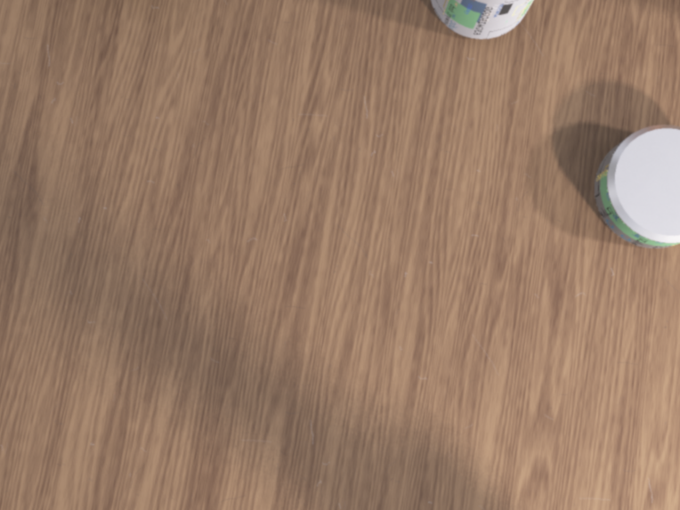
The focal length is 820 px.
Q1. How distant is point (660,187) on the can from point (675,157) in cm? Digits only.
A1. 2.5

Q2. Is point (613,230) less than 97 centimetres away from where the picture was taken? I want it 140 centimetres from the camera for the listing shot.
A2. Yep

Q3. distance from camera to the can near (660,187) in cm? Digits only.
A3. 58

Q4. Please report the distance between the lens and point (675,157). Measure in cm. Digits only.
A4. 58.4

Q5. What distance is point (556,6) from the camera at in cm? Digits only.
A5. 63.4

